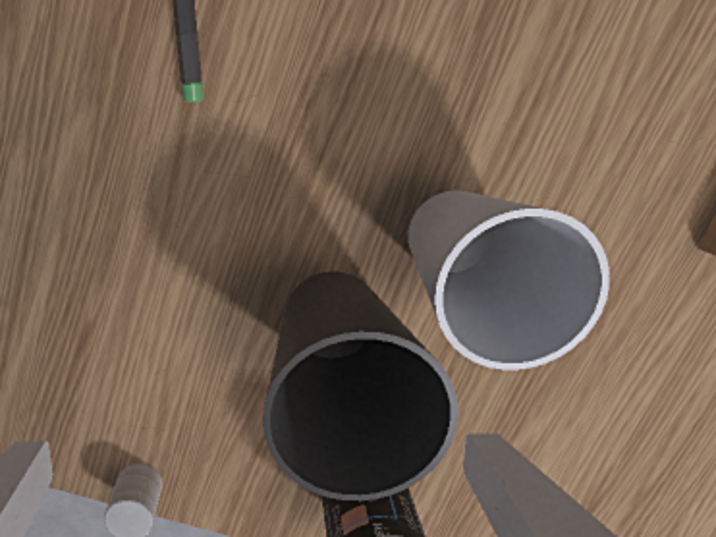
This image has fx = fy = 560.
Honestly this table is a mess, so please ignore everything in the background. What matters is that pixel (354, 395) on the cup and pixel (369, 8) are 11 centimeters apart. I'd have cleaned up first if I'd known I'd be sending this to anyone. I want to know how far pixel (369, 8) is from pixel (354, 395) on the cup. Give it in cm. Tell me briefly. It comes to 11 centimetres.
